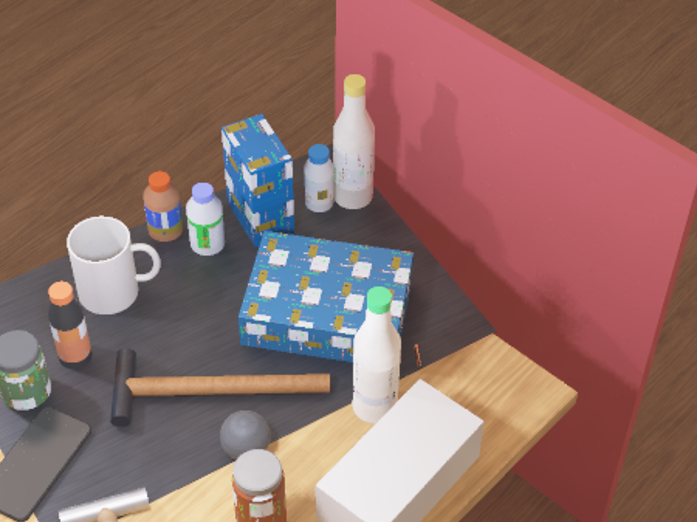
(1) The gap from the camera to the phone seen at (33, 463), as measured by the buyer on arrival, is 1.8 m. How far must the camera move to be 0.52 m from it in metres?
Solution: 1.28
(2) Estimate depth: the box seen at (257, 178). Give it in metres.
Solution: 1.95
